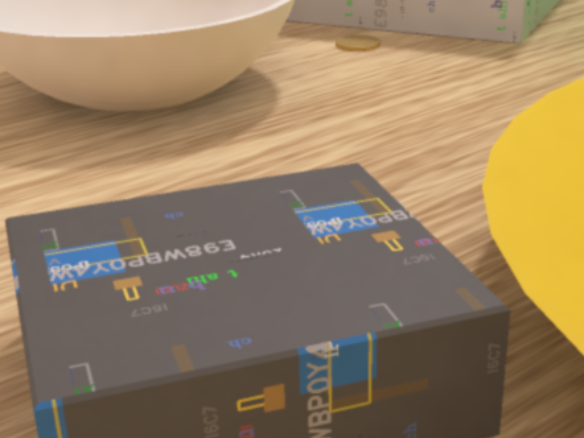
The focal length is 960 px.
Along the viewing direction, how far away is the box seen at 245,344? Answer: 0.154 metres.
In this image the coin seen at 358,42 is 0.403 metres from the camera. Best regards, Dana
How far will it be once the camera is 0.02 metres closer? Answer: 0.383 metres.
